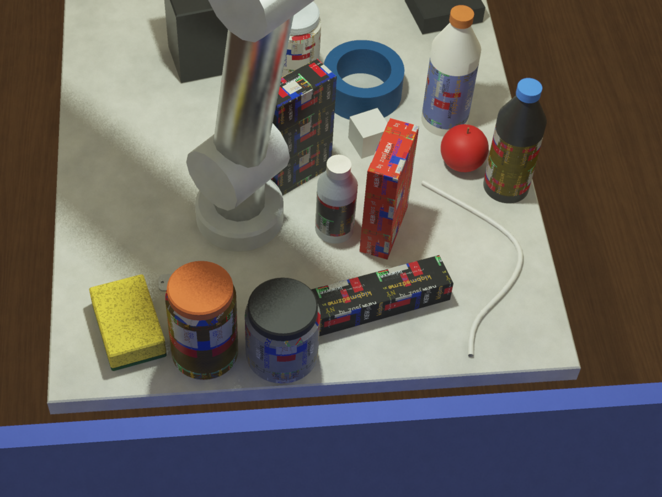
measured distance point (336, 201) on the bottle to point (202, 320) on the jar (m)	0.26
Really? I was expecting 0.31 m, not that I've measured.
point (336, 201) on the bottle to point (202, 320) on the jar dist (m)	0.26
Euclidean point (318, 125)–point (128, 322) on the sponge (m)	0.35
